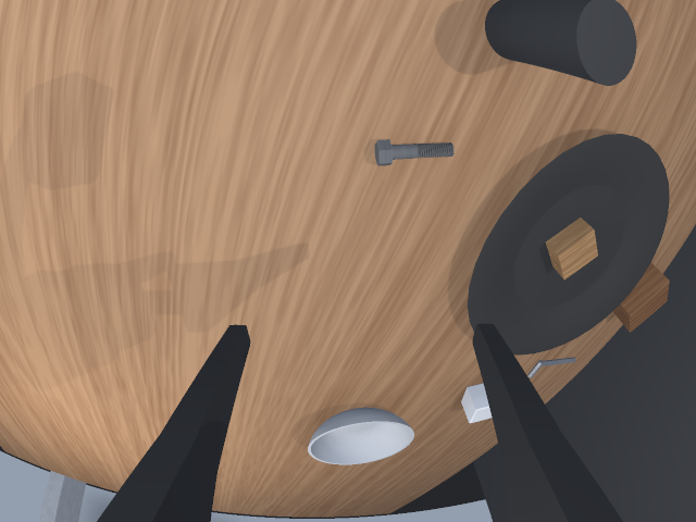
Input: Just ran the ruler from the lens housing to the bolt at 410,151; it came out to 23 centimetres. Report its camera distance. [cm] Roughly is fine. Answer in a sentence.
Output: It's 23 centimetres, as stated.
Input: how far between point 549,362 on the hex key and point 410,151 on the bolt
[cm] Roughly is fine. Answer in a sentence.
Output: It comes to 41 centimetres.
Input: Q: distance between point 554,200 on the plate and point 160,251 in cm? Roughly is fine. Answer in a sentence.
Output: I get 35 centimetres.
